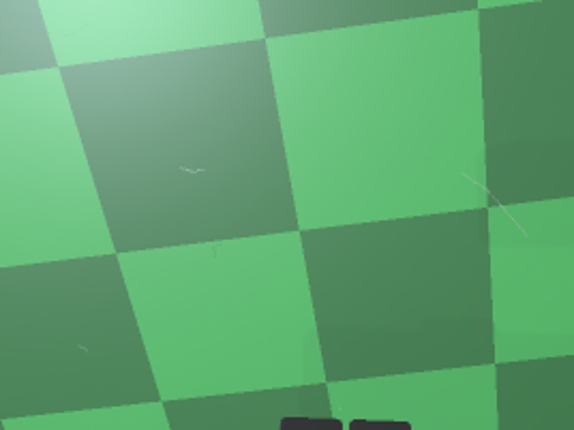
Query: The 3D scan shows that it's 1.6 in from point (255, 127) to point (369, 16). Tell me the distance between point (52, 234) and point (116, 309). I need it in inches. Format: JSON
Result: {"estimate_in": 1.1}
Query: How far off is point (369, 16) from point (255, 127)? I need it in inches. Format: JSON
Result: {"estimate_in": 1.6}
